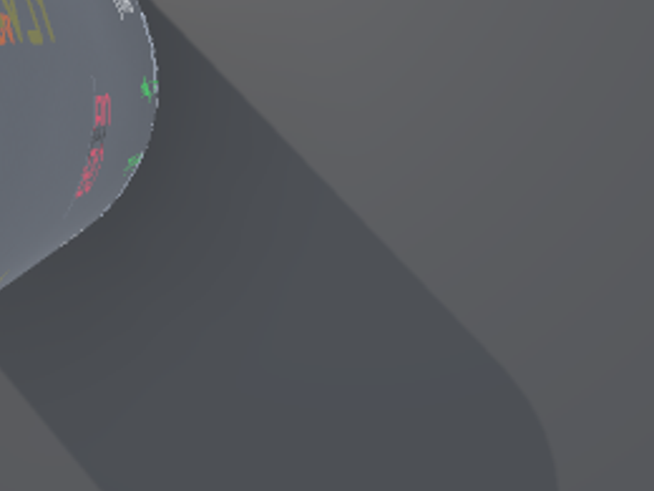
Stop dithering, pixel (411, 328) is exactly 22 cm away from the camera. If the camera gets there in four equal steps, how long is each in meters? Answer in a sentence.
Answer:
That comes to 0.055 m.
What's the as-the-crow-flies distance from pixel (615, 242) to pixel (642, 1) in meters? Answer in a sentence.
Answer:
The segment joining pixel (615, 242) and pixel (642, 1) has a length of 0.044 m.
